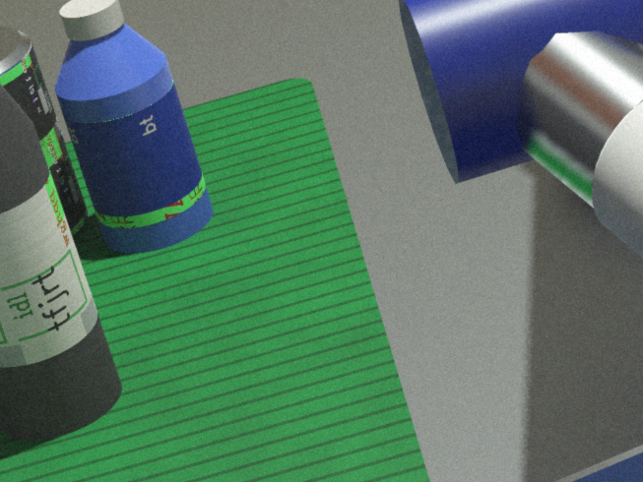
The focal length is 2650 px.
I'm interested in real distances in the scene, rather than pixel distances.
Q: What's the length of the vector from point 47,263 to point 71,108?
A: 6.5 inches.
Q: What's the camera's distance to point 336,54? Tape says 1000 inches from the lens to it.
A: That 1000 inches doesn't fit this picture. I'd estimate 60 inches.
